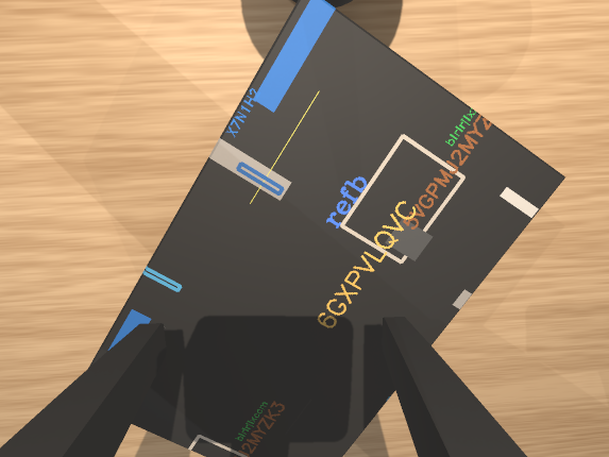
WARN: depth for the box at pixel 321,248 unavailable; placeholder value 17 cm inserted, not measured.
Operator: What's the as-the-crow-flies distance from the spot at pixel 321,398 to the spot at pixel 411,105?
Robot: ~12.6 cm
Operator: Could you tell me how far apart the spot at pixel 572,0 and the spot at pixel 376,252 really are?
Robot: ~19.1 cm
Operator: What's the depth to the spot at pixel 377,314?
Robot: ~16 cm
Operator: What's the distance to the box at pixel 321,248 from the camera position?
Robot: ~15.1 cm
